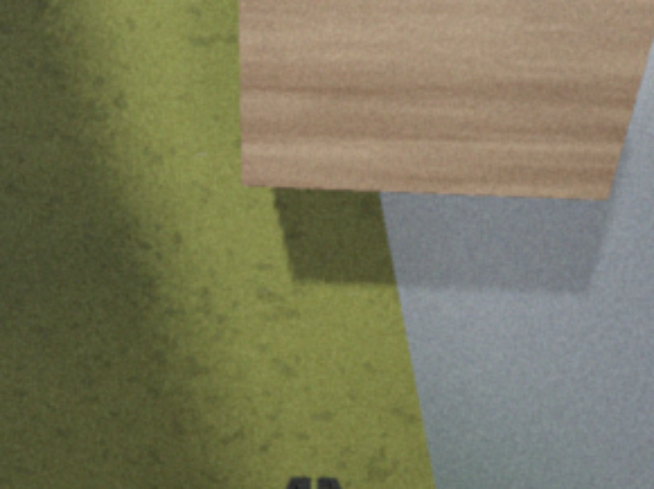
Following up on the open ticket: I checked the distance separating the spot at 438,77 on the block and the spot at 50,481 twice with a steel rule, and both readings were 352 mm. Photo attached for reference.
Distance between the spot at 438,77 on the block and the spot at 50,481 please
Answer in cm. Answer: 35.2 centimeters.
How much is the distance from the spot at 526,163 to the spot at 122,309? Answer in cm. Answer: 22.4 centimeters.
